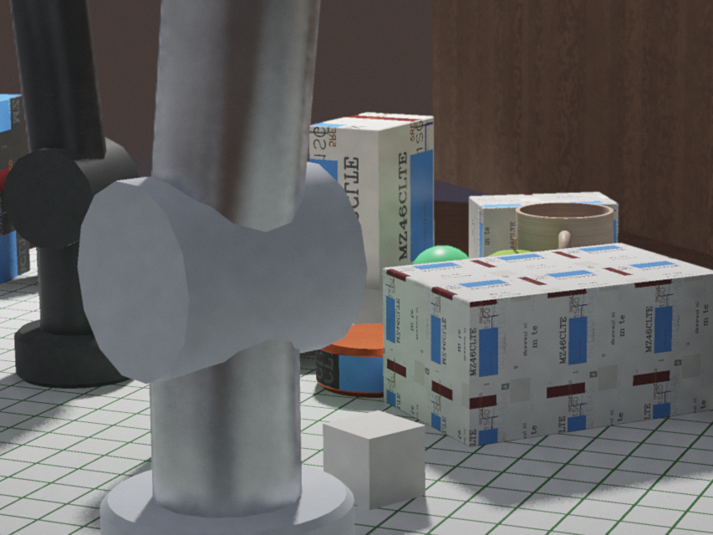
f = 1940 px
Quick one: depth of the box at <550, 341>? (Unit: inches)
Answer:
48.7 in
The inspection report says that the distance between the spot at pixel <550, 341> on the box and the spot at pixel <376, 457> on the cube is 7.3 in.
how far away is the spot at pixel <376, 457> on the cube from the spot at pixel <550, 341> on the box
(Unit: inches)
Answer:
7.3 in
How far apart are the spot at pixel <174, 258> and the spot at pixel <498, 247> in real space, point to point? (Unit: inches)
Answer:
30.7 in
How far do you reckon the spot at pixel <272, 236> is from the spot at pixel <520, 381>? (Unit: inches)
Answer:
12.6 in
